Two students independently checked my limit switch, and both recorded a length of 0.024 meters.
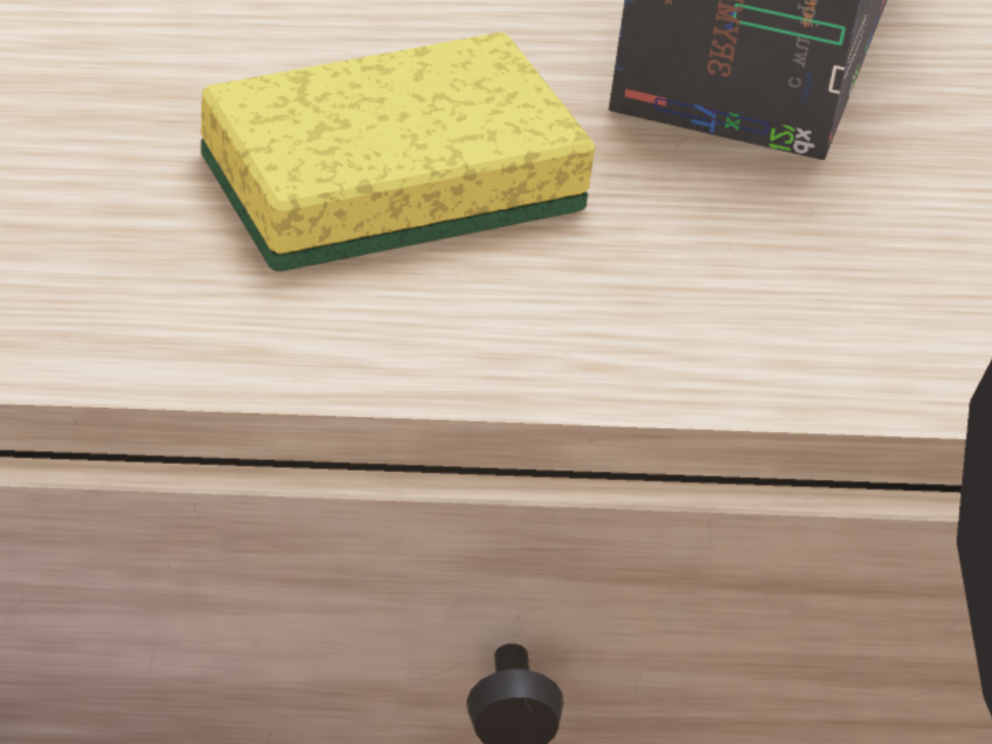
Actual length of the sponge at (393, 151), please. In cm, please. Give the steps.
Distance ≈ 81.0 cm
Opposite edges: (219, 183), (569, 113)
Apparent size = sqrt((569 - 219)^2 + (183 - 113)^2) = 357 px
Focal length ≈ 2670 px
Physical size = distance * apparent size / focal length = 81.0 * 357 / 2670 = 10.8 cm
